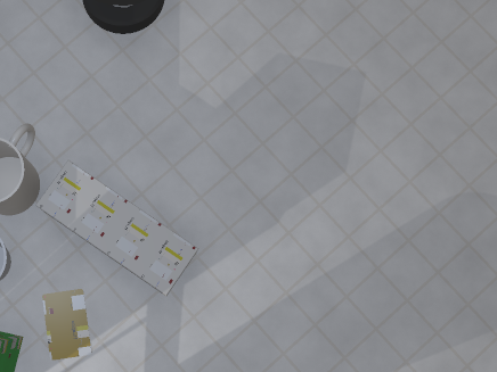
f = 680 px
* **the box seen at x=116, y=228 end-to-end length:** 195 mm.
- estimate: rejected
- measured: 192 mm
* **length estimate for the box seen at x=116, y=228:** 192 mm.
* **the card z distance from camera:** 863 mm.
